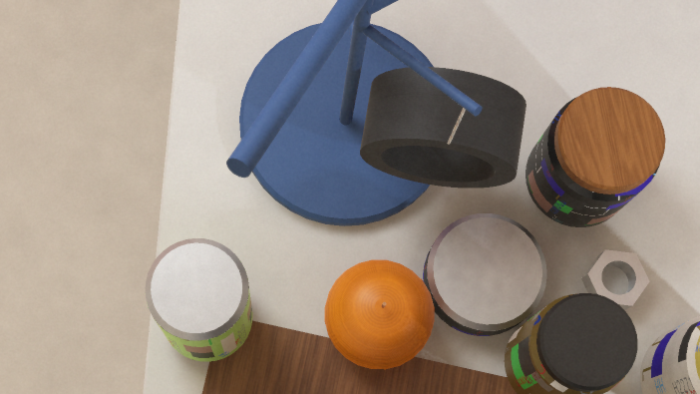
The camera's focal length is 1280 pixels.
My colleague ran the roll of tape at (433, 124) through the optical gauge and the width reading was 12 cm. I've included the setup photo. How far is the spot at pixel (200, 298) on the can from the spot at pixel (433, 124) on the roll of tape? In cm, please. ~21.7 cm.
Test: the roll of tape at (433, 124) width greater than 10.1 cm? Yes.
